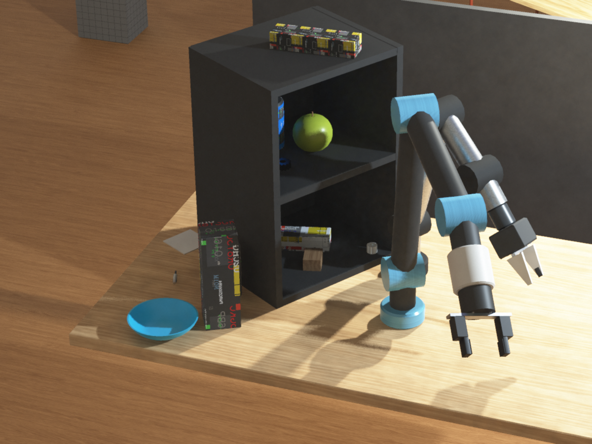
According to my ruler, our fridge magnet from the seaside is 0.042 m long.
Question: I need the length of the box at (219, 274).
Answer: It's 0.23 m long.

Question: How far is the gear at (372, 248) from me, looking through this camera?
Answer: 3.76 m, roughly.

